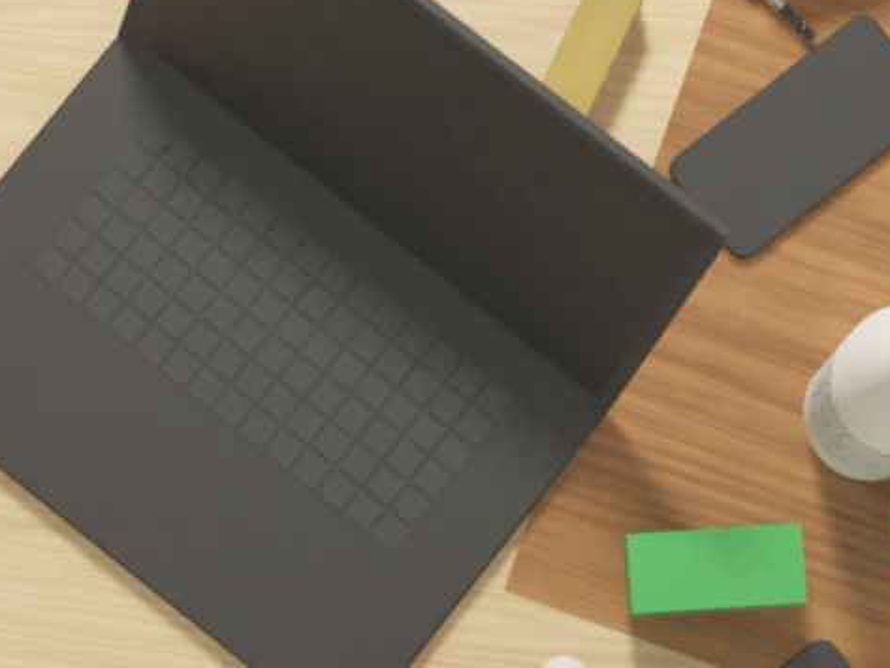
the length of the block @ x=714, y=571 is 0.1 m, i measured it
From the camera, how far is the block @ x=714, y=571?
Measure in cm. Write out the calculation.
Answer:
Actual size ≈ 10.0 cm (your figure)
Edges: (624, 576), (803, 565)
Apparent size = sqrt((803 - 624)^2 + (576 - 565)^2) = 179 px
Focal length ≈ 3610 px
Distance from the camera = focal length * actual size / apparent size = 3610 * 10.0 / 179 = 201.7 cm
